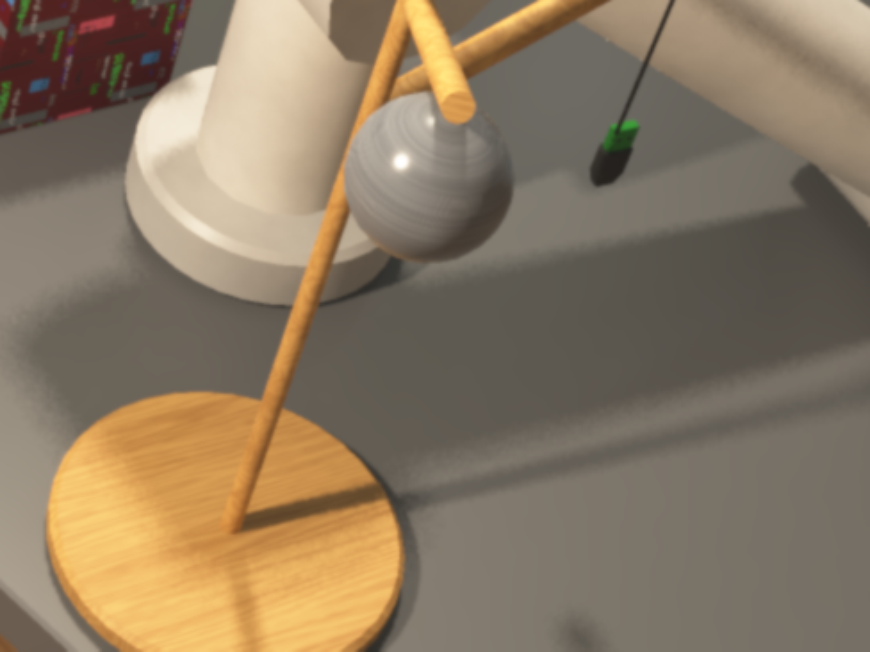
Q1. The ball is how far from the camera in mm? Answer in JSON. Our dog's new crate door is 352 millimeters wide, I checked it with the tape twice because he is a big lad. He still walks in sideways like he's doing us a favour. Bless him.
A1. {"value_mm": 980}

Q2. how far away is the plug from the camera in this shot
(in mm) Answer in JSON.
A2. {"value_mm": 1234}

